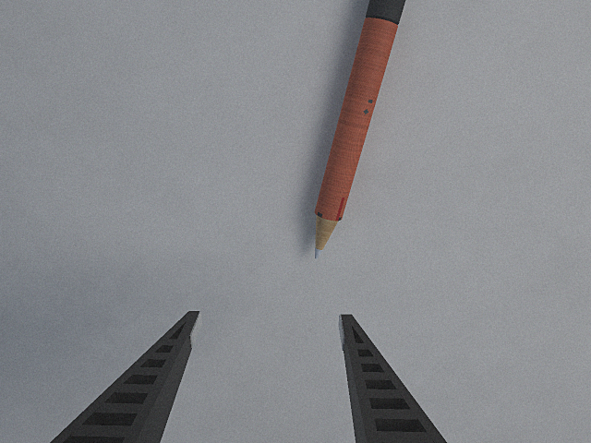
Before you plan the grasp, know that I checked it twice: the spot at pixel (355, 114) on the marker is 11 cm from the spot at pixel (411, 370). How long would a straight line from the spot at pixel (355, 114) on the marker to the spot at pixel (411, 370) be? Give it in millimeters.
110
